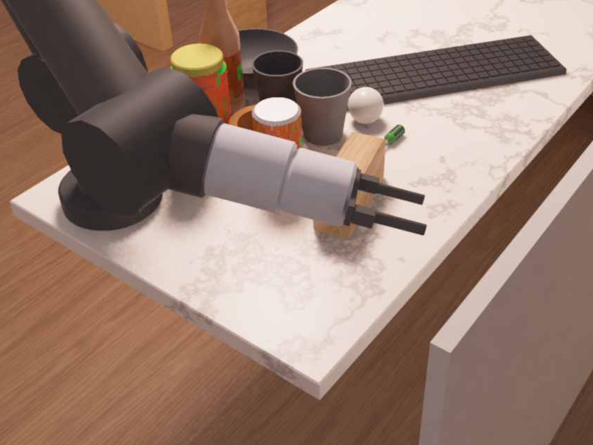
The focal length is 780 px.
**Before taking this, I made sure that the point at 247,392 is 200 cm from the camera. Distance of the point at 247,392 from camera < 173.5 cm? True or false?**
False

